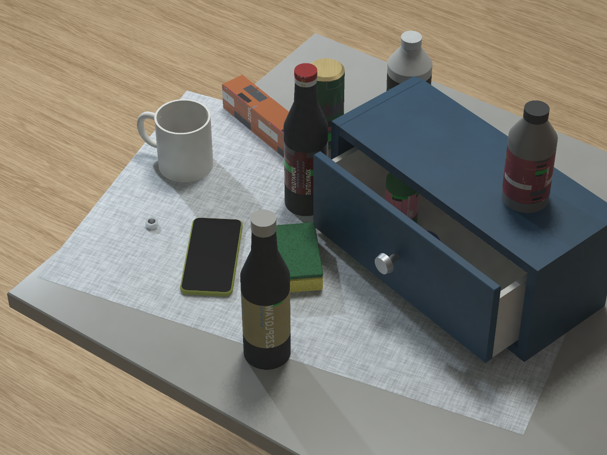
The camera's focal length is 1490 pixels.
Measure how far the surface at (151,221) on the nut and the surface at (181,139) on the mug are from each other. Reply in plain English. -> Straight-line distance, the surface at (151,221) on the nut to the surface at (181,139) on the mug: 0.12 meters.
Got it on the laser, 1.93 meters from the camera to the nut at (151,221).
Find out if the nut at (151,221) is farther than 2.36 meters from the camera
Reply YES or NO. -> NO
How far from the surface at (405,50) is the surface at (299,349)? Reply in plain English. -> The direct distance between the surface at (299,349) and the surface at (405,50) works out to 0.46 meters.
